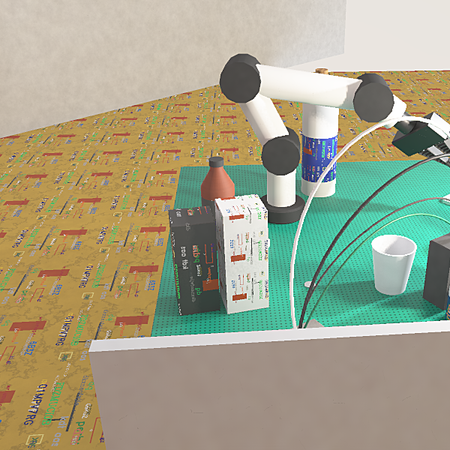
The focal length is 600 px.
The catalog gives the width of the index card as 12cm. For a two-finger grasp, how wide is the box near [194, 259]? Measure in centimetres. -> 7
